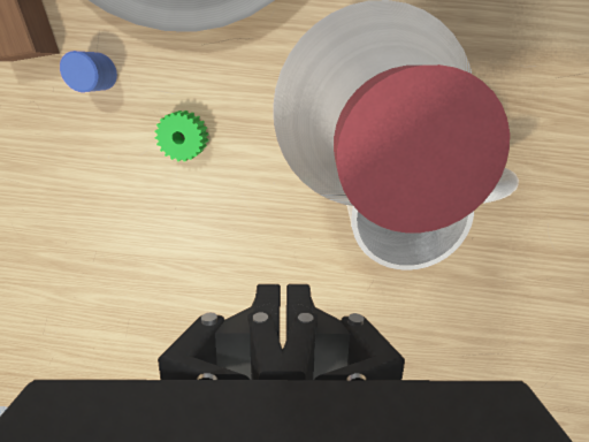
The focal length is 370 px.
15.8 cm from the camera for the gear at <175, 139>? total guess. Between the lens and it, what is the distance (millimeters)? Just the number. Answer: 265
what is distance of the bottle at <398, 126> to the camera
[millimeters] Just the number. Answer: 64
